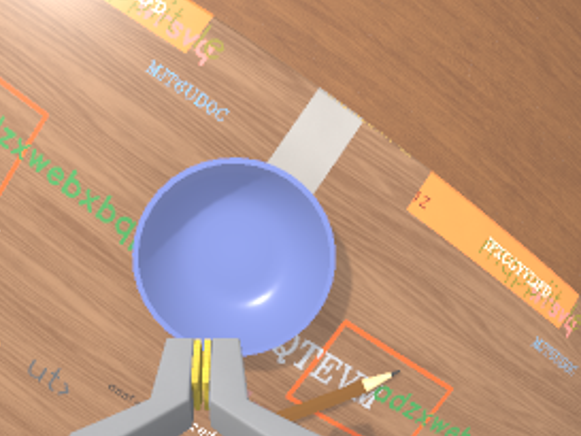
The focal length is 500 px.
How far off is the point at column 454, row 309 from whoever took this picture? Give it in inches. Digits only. 11.7
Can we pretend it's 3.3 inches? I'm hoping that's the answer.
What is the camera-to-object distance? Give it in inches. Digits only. 11.7
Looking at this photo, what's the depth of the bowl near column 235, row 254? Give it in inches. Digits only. 10.8
